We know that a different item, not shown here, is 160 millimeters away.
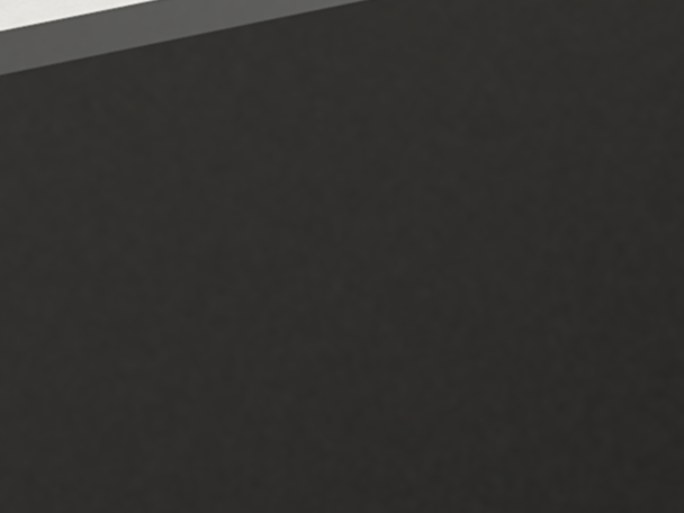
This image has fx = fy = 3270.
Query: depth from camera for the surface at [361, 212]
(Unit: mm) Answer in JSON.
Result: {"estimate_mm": 456}
